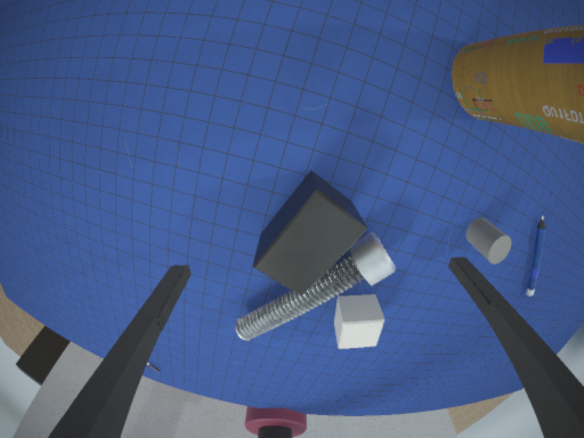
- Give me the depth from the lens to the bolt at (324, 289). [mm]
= 164
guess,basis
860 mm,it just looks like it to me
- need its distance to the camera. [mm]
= 164
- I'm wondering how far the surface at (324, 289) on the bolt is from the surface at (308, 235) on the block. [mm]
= 54
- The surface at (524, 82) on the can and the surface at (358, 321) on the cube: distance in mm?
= 173
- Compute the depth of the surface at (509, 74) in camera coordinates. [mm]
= 75
